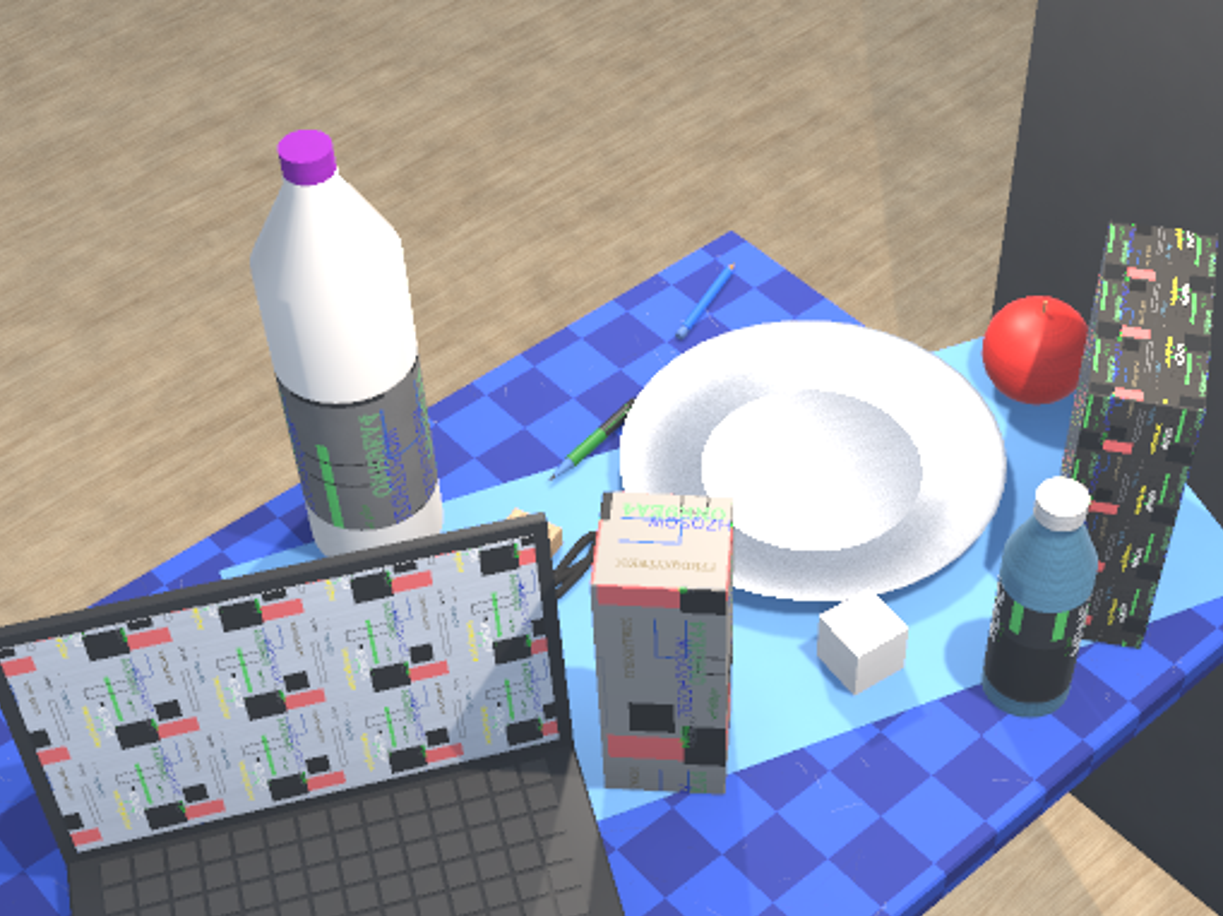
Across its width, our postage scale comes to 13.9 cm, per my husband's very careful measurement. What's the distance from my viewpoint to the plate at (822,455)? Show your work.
Actual span ≈ 26.3 cm
Opposite edges: (621, 460), (1005, 460)
Span in pixels = 1005 - 621 = 384 px
Focal length ≈ 1950 px
Depth = focal length × actual span / span in pixels = 1950 × 26.3 / 384 = 133.6 cm
